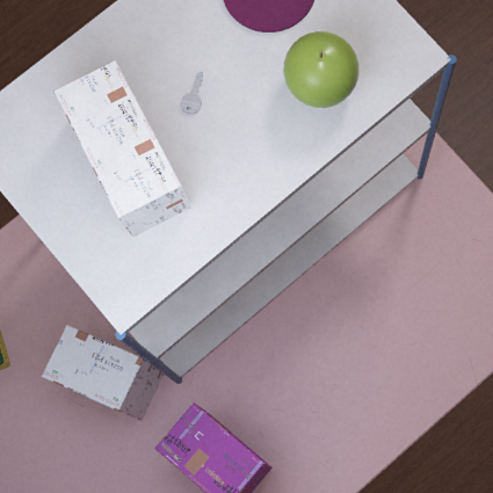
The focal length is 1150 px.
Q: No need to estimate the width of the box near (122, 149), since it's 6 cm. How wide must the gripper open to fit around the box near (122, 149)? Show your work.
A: True span = 6.0 cm (given)
So the width is 6.0 cm.
